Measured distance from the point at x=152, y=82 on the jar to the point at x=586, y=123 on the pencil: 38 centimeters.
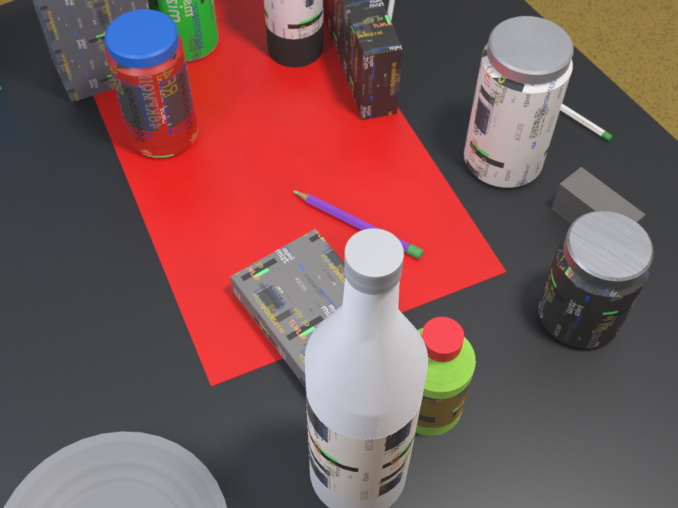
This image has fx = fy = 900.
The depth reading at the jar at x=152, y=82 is 70.2 centimeters.
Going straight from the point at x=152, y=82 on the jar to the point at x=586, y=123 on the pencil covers 38 centimeters.
